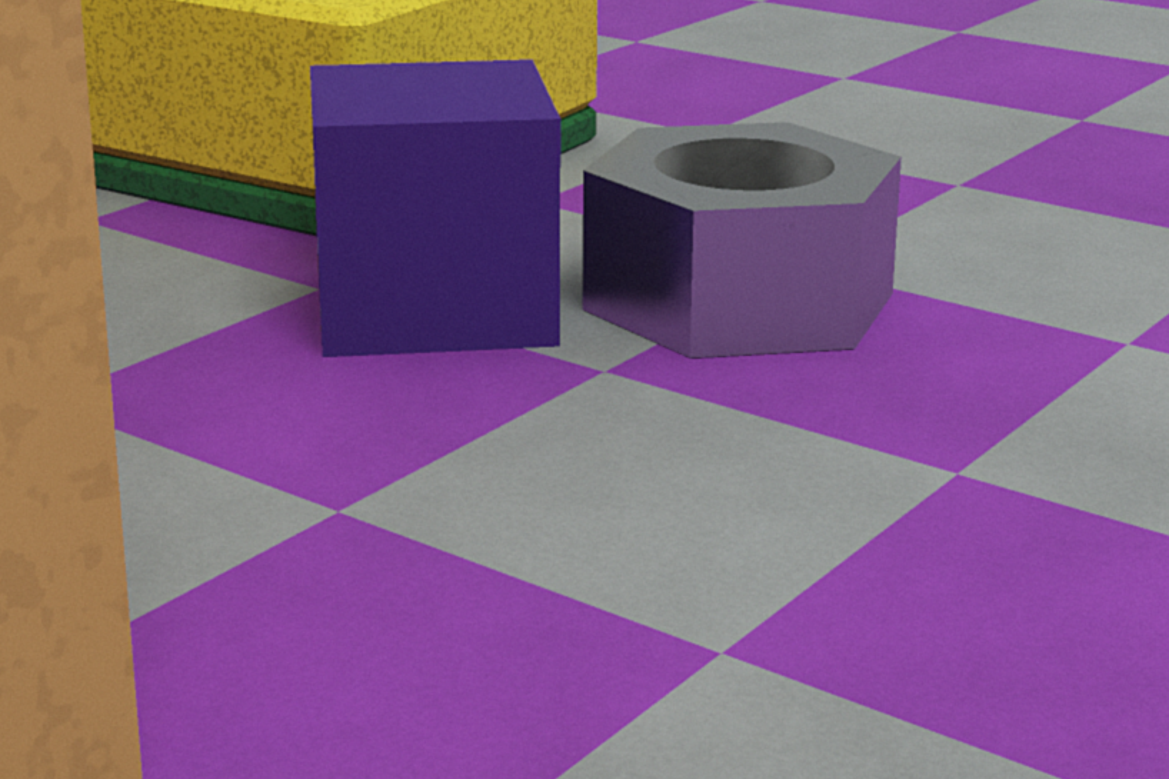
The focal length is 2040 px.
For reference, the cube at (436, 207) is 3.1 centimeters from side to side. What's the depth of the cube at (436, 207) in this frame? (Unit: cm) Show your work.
True span ≈ 3.1 cm (your figure)
Edges: (317, 211), (559, 201)
Apparent span = √((559 - 317)² + (211 - 201)²) = 242 px
Depth = focal length · true span / apparent span = 2040 · 3.1 / 242 = 26.1 cm
